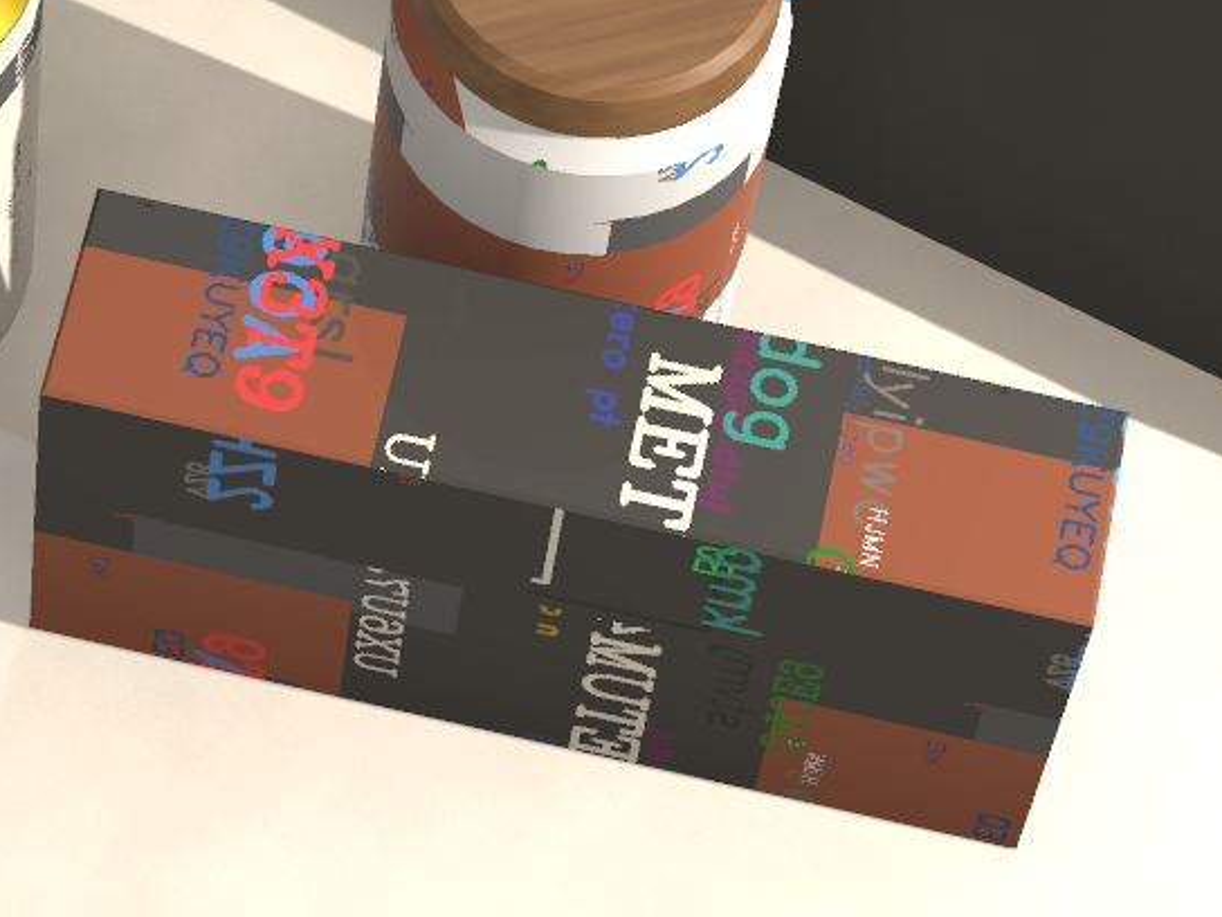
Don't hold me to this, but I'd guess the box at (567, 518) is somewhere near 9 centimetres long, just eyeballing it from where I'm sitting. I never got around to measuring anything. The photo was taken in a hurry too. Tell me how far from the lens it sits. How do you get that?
Physical span ~ 17.5 cm
Edges: (38, 401), (1091, 635)
Apparent span = sqrt((1091 - 38)**2 + (635 - 401)**2) = 1079 px
Focal length ~ 6200 px
Distance from the camera = focal length * physical span / apparent span = 6200 * 17.5 / 1079 = 100.6 cm
